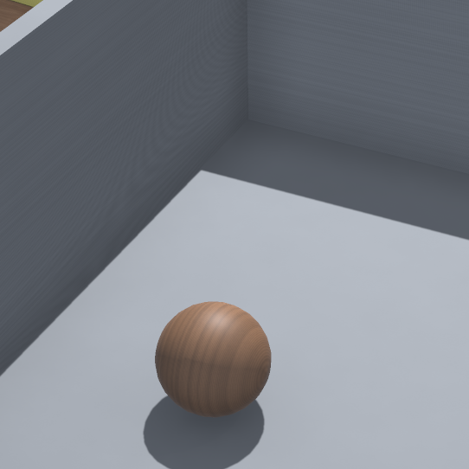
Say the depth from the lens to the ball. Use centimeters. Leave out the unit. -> 74.7
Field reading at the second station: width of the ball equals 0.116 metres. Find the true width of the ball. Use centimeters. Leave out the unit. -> 11.6
